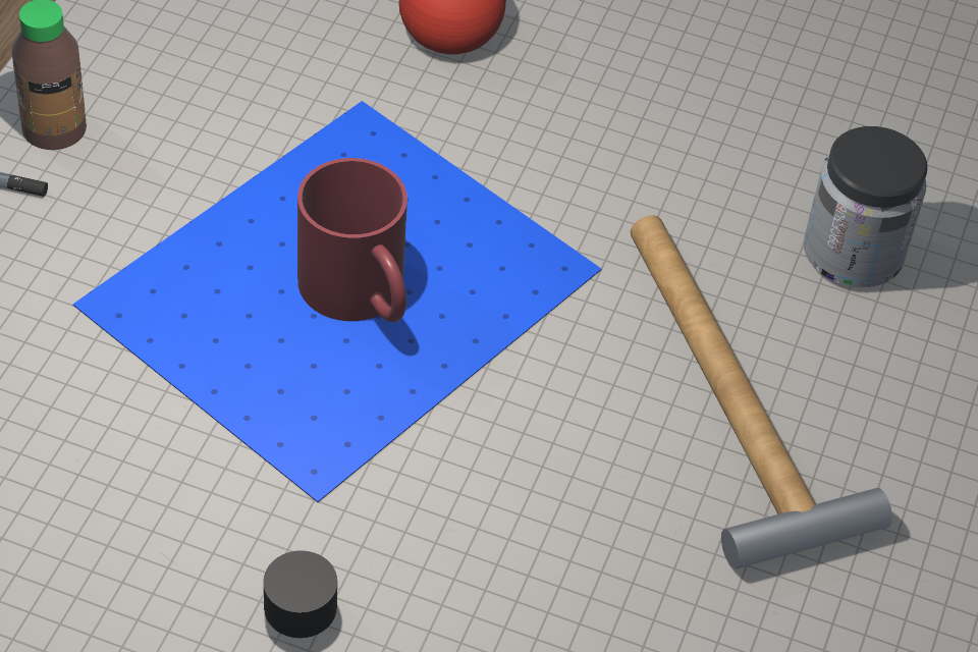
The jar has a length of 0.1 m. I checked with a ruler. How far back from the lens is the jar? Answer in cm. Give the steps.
Physical size = 10.0 cm (your figure)
Edges: (842, 283), (889, 129)
Size in pixels = √((889 − 842)² + (283 − 129)²) = 161 px
Focal length ≈ 2270 px
Distance from the camera = focal length × physical size ÷ size in pixels = 2270 × 10.0 ÷ 161 = 141.0 cm
